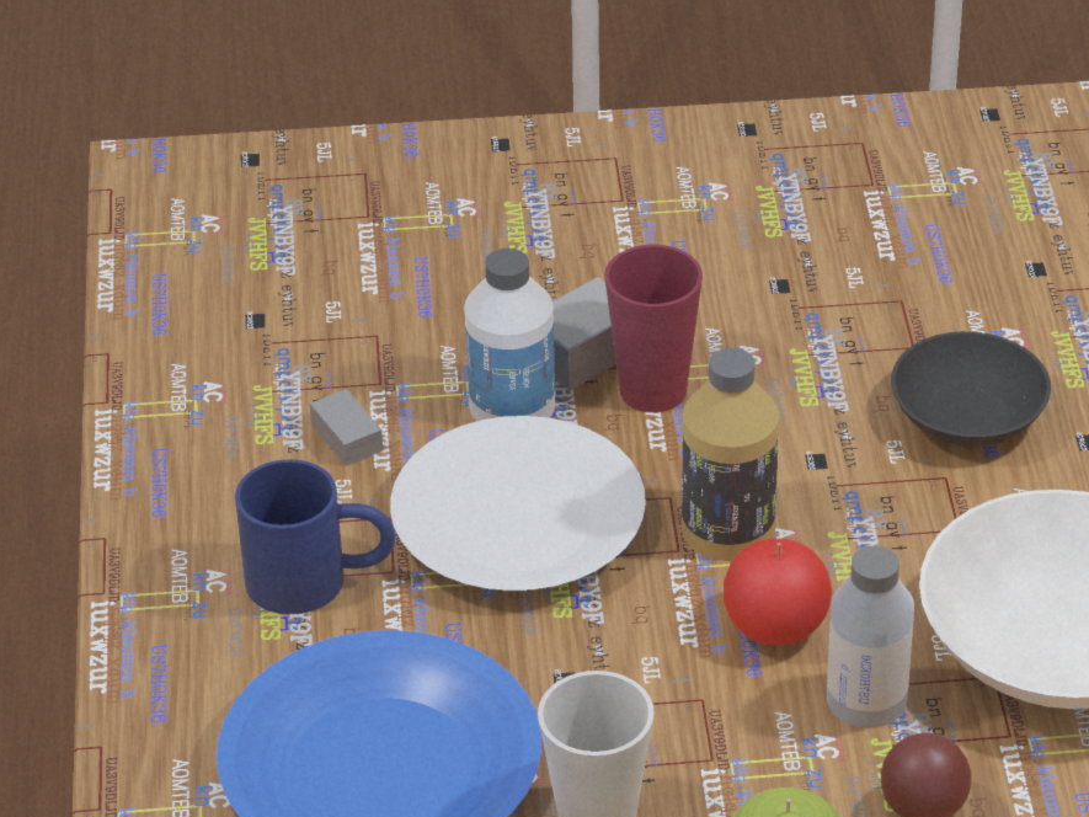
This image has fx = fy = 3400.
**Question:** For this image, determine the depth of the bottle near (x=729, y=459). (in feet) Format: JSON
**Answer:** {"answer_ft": 7.3}

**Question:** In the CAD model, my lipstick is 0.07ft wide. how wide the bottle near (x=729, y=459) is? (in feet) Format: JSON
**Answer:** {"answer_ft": 0.2}

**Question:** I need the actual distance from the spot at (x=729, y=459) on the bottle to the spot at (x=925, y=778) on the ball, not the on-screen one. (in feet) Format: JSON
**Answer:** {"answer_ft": 0.9}

